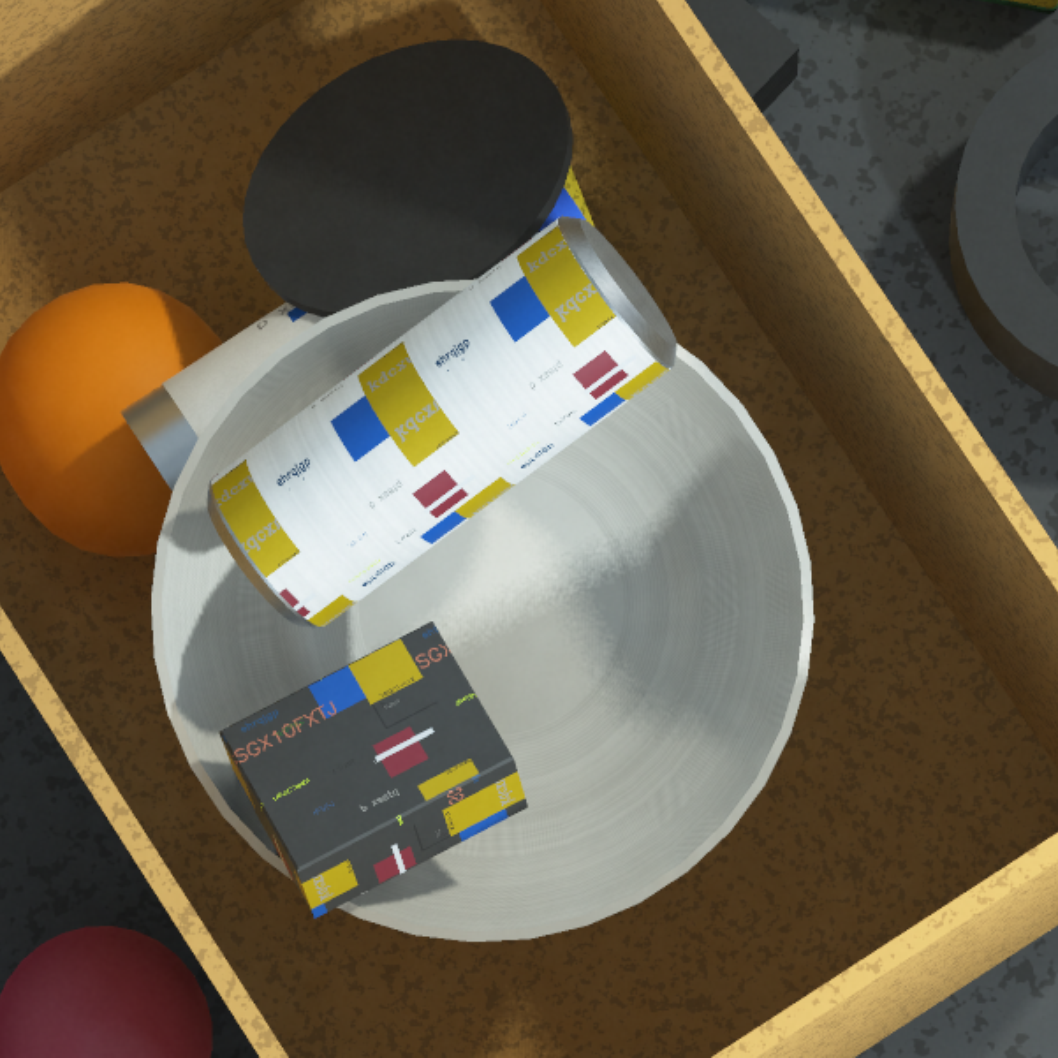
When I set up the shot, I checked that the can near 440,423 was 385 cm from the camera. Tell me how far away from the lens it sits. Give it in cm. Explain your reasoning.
Distance from the camera ≈ 385.0 cm (given)
Answer: 385.0 cm
